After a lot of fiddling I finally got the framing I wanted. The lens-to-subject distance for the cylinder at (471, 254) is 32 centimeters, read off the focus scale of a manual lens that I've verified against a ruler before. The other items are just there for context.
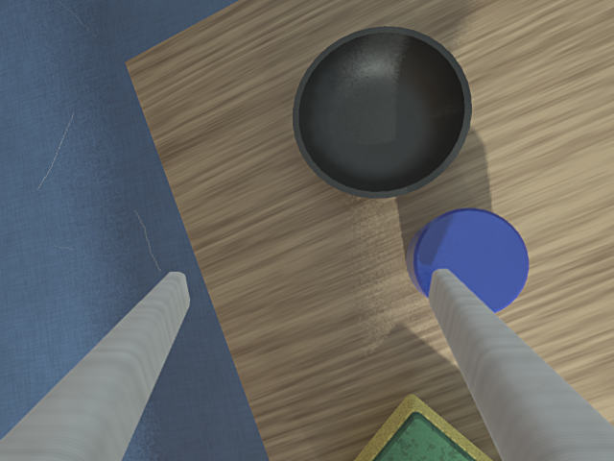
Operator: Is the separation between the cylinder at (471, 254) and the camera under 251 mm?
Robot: no
